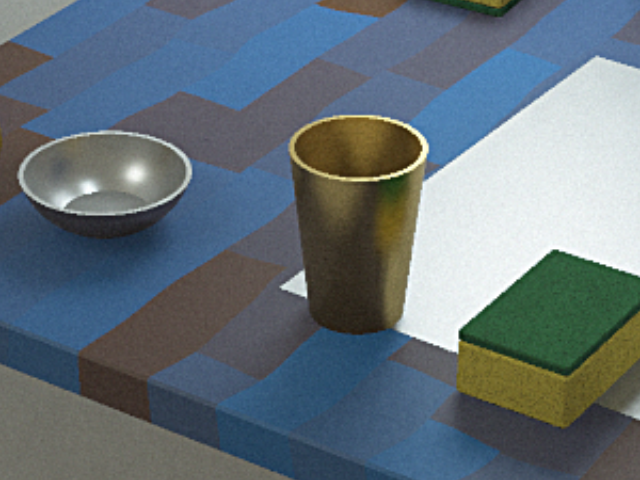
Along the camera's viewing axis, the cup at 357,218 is 165 cm out.
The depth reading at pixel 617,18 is 204 cm.
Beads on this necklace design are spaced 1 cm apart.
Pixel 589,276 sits 168 cm from the camera.
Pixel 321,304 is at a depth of 169 cm.
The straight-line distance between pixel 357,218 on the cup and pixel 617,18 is 45 cm.
